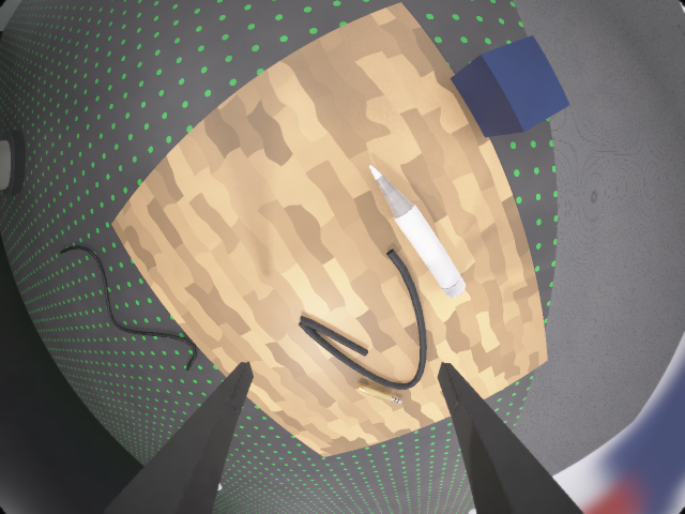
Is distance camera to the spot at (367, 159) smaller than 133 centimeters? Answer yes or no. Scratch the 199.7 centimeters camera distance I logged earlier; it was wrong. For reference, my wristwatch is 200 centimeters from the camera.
Yes
